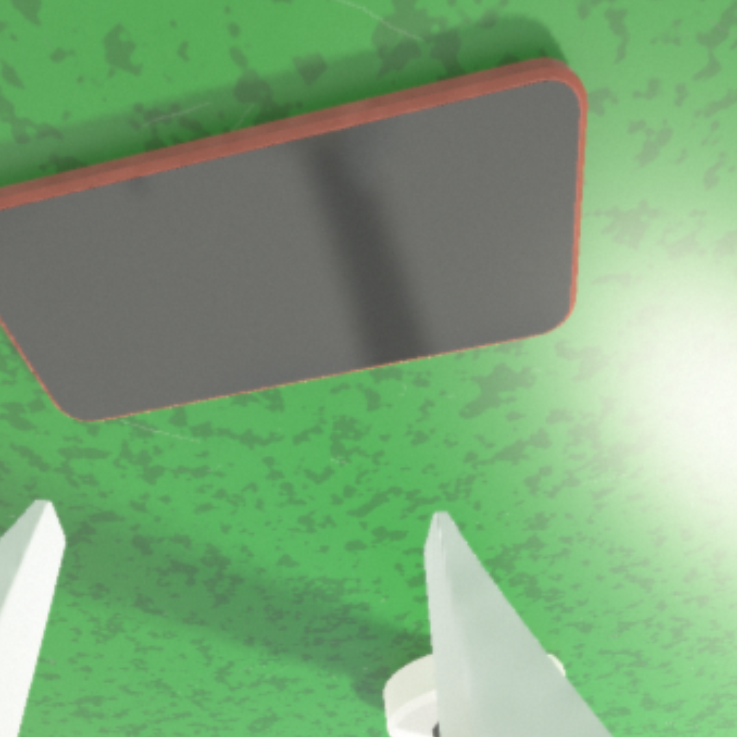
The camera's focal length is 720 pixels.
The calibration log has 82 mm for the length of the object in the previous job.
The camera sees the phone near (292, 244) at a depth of 170 mm.
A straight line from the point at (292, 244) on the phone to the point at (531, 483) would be 129 mm long.
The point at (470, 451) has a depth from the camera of 236 mm.
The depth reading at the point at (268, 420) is 218 mm.
